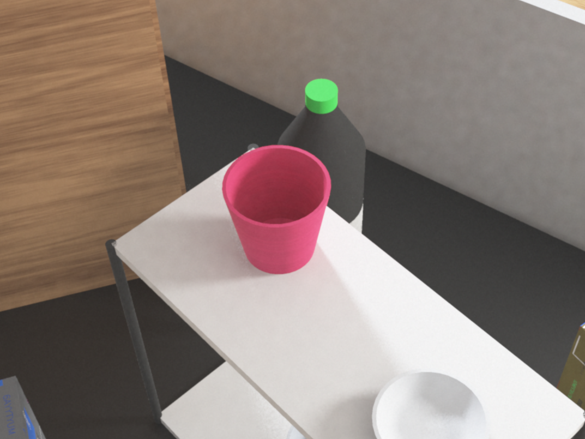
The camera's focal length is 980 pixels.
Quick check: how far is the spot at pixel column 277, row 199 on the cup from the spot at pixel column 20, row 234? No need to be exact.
About 0.37 m.
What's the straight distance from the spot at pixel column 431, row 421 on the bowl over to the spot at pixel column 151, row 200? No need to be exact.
About 0.48 m.
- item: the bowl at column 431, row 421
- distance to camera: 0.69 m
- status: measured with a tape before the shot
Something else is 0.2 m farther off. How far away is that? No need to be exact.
0.89 m.
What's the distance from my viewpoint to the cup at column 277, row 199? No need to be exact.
About 0.8 m.
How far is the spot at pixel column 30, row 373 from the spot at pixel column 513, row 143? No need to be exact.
About 0.6 m.
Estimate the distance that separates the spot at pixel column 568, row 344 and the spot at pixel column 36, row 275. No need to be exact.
About 0.6 m.
